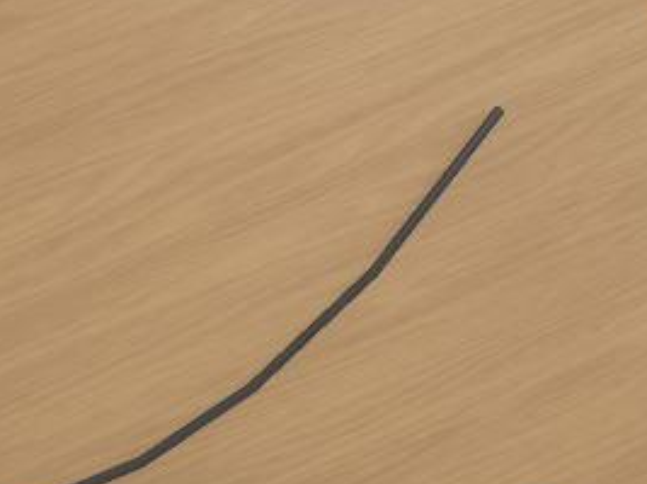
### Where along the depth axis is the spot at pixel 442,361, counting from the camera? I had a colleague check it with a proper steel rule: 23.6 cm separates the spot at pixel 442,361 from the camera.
23.6 cm

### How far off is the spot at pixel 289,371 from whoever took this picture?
22.7 cm

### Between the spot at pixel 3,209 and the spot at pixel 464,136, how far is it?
15.4 cm

